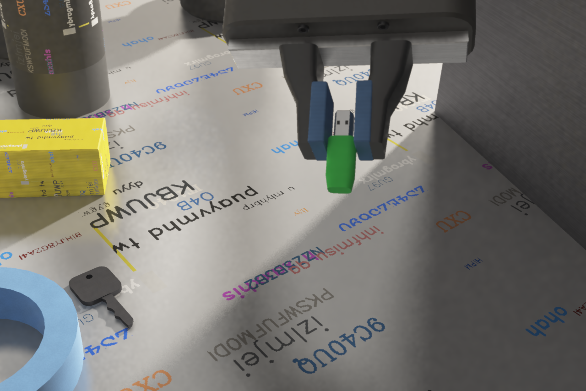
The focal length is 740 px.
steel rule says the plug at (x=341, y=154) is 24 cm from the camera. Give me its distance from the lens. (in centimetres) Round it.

It's 24 cm, as stated.

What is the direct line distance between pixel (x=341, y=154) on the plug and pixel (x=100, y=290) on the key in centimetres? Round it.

Straight line: 15 cm.

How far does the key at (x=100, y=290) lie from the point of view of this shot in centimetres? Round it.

That's 34 cm.

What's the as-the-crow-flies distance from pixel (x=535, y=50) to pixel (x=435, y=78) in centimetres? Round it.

I get 15 cm.

